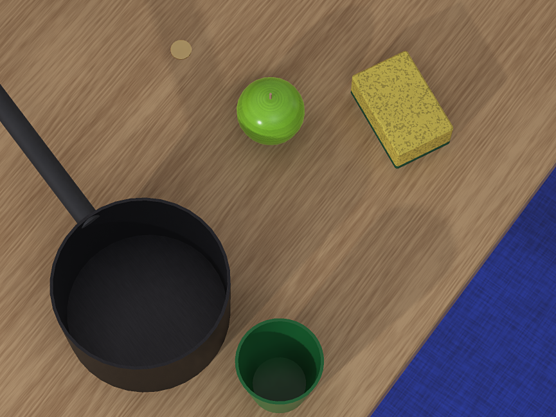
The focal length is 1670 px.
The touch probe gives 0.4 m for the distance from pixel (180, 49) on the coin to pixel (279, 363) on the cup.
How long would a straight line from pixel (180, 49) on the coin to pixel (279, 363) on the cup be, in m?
The distance from pixel (180, 49) on the coin to pixel (279, 363) on the cup is 0.4 m.

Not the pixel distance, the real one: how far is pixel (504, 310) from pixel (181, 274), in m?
As the crow flies, pixel (504, 310) to pixel (181, 274) is 1 m.

